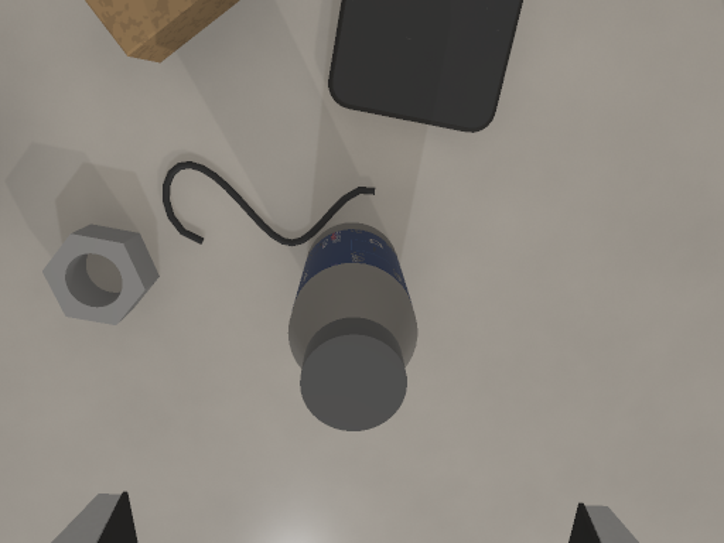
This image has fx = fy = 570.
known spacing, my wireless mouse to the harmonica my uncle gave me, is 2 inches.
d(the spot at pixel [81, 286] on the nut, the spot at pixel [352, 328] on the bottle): 6 inches
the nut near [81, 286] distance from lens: 10 inches
